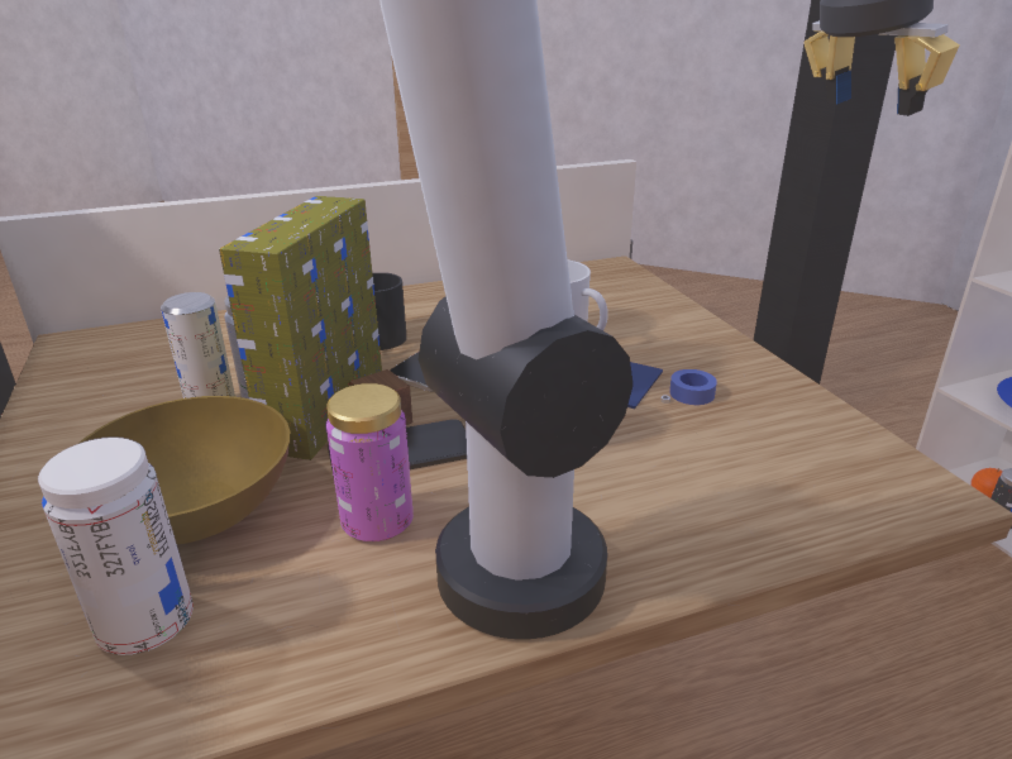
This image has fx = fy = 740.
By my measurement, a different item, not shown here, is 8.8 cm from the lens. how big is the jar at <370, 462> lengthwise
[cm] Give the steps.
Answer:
Distance ≈ 62.4 cm
Edges: (360, 384), (382, 539)
Span in pixels = √((382 − 360)² + (539 − 384)²) = 157 px
Actual span = distance × span in pixels ÷ focal length = 62.4 × 157 ÷ 740 = 13.2 cm
